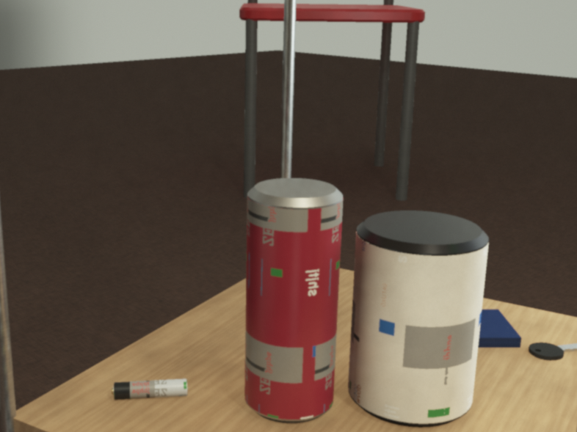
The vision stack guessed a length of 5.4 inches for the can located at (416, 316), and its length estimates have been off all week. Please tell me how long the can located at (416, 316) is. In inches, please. 4.9
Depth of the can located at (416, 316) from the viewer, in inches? 17
